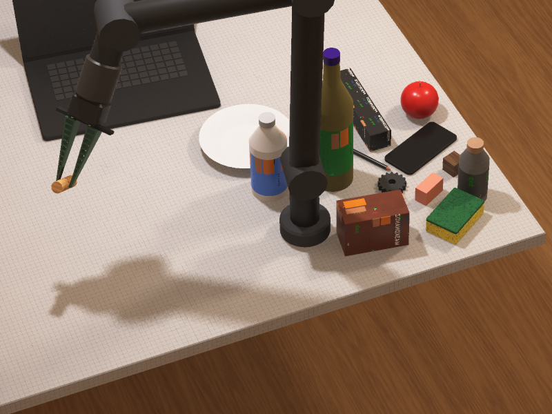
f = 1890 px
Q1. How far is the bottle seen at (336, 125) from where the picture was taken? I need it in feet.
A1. ~11.1 ft

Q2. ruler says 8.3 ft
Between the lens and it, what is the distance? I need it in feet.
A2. 8.3 ft

